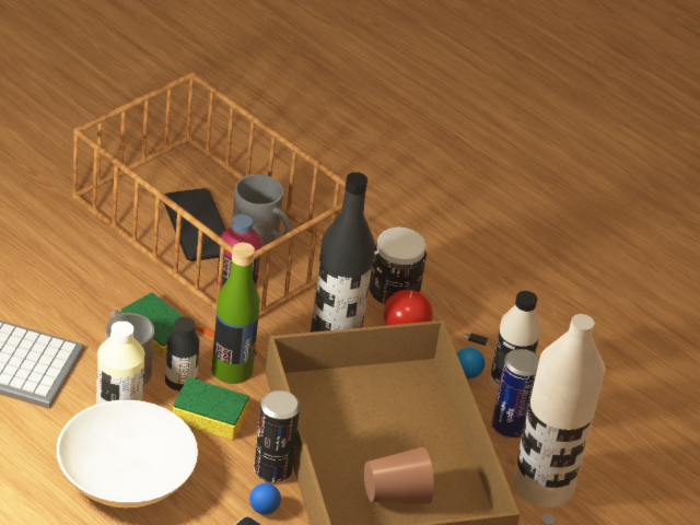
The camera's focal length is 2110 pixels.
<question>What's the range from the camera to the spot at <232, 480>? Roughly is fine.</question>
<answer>9 ft</answer>
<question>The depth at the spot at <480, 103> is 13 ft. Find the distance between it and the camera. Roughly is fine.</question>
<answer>13 ft</answer>
